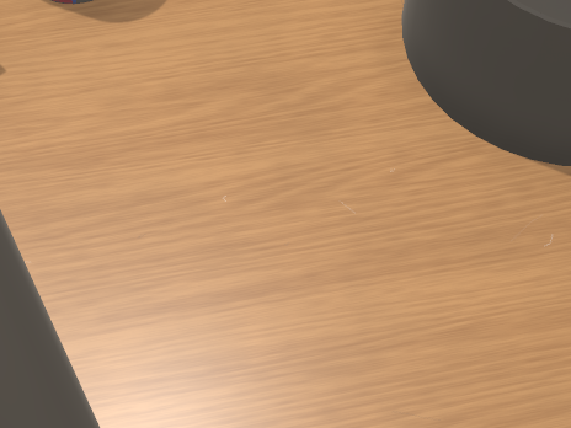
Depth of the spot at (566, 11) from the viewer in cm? 75.7 cm
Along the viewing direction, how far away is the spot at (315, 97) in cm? 71.7 cm
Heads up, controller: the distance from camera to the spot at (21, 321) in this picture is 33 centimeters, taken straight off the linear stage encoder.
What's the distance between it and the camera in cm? 33 cm
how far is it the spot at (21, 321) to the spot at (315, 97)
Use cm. 38.6 cm
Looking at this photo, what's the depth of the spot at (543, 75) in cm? 61.8 cm
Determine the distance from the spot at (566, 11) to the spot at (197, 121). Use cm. 23.1 cm
